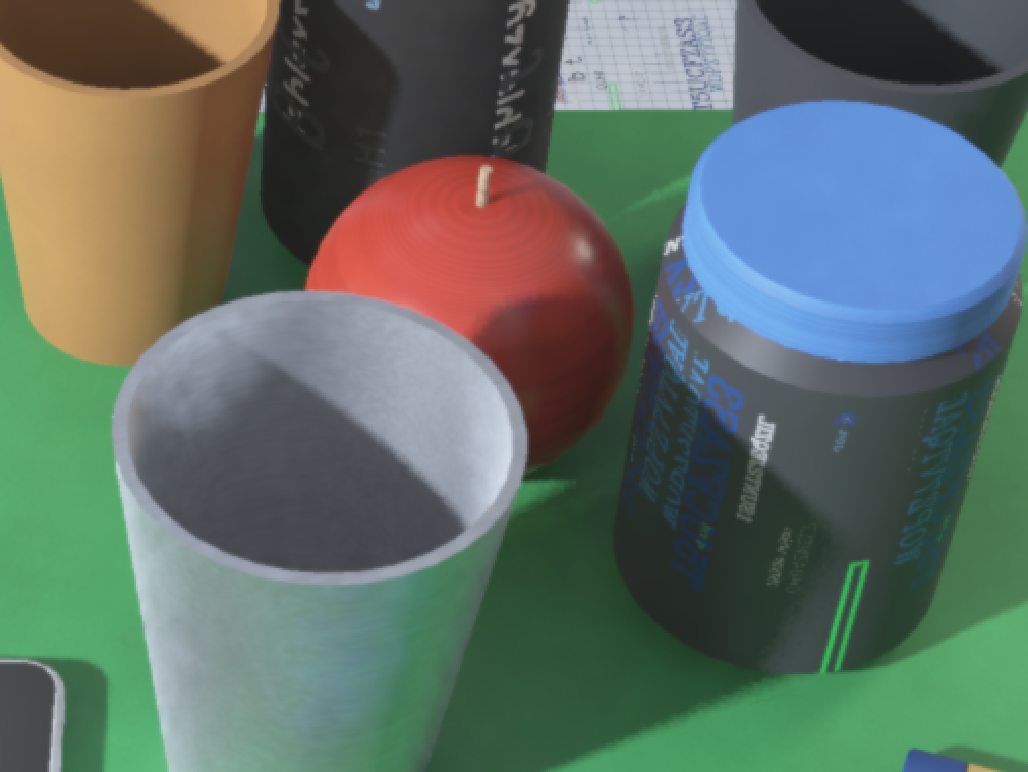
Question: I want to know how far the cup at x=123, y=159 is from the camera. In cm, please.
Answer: 70.6

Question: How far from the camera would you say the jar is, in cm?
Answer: 63

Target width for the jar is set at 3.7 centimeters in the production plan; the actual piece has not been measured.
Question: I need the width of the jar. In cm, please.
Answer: 7.6

